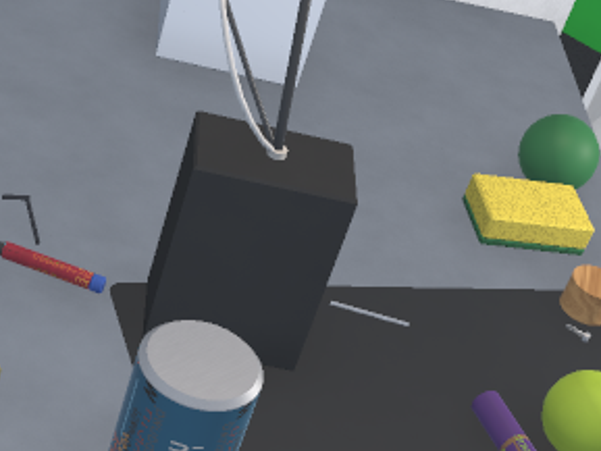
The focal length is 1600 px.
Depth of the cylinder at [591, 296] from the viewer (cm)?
122 centimeters.

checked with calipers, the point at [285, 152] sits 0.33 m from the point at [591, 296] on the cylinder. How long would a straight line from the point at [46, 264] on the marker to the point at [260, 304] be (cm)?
16.1 centimeters.

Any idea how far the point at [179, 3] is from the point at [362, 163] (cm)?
20.9 centimeters.

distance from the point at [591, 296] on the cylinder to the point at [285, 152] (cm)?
33 centimeters.

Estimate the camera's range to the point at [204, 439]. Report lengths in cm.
92.9 centimeters.

